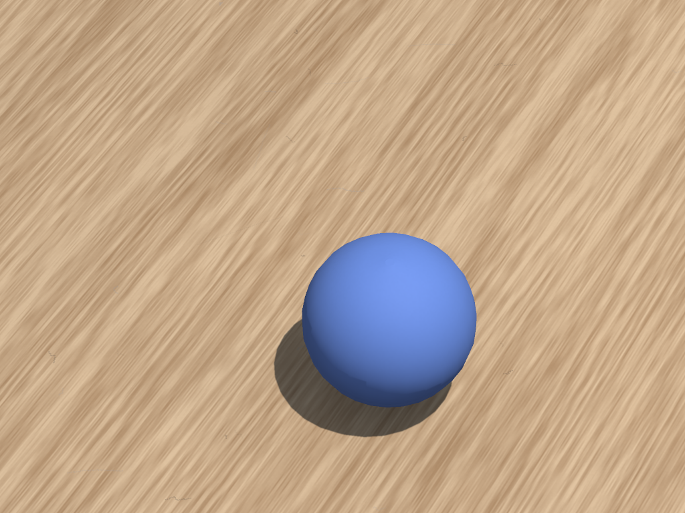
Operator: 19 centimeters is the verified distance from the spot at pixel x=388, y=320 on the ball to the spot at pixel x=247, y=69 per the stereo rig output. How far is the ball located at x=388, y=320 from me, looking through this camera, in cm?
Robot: 75.5
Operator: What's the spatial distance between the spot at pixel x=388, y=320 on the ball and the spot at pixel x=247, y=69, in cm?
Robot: 19
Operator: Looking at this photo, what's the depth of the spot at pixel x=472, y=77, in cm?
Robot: 90.7
